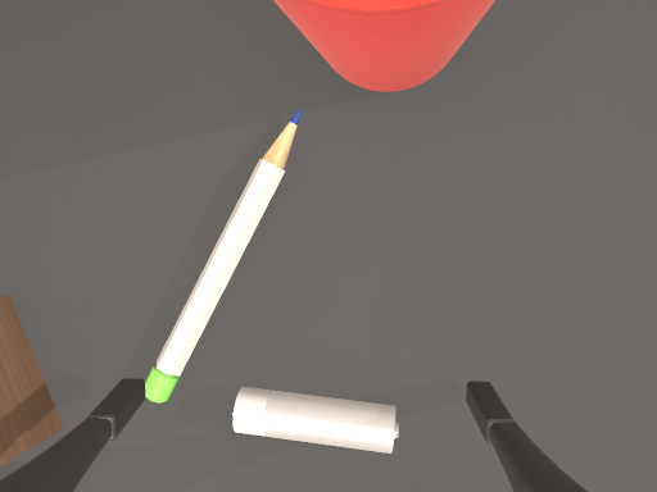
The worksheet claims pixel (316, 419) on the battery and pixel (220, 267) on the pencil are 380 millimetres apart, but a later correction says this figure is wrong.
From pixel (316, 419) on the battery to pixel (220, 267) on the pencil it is 56 millimetres.
